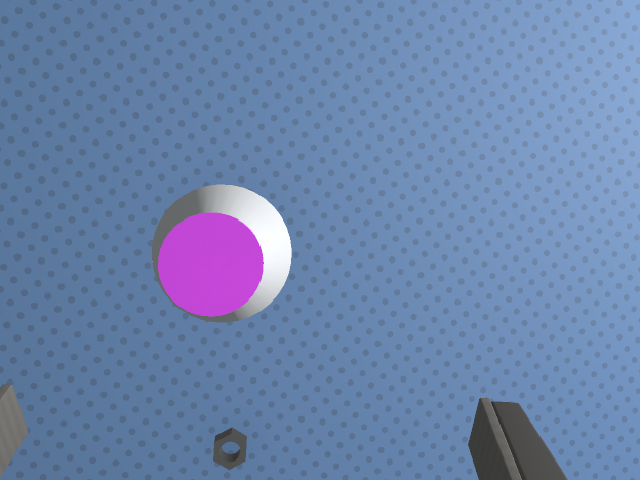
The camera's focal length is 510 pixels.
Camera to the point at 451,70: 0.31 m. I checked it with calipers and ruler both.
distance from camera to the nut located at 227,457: 0.296 m
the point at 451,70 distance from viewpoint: 0.31 m
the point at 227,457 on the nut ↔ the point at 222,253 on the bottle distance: 0.2 m
